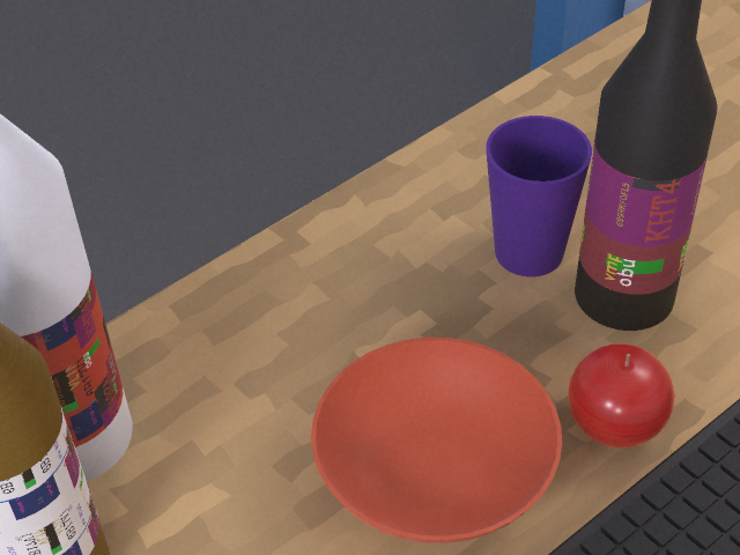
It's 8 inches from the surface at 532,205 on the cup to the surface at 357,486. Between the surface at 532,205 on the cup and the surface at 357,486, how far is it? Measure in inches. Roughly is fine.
8 inches

